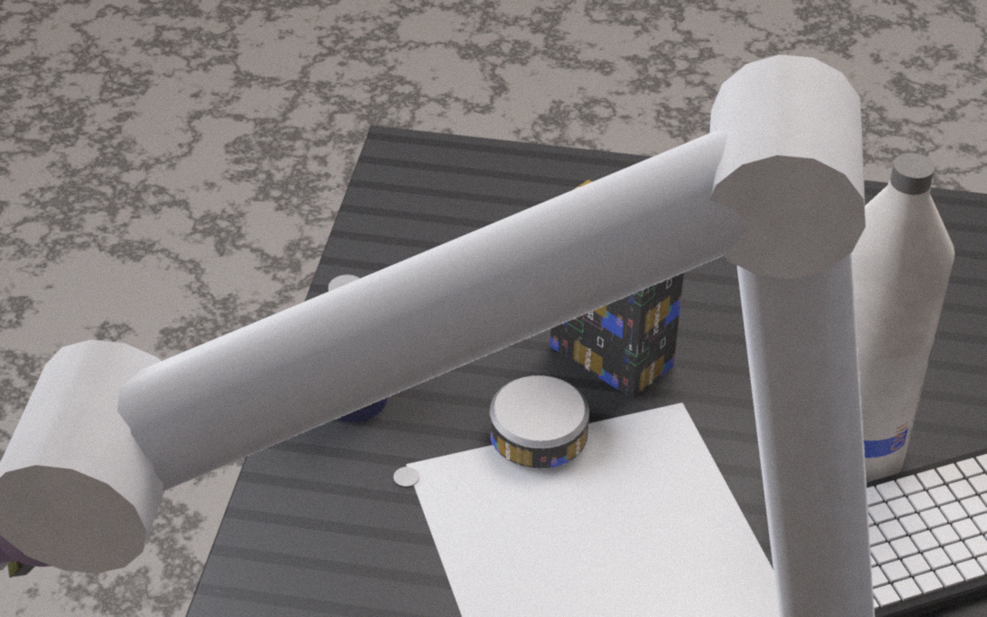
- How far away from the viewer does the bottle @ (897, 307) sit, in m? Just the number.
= 1.32
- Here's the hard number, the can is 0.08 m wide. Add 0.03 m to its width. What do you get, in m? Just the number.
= 0.11
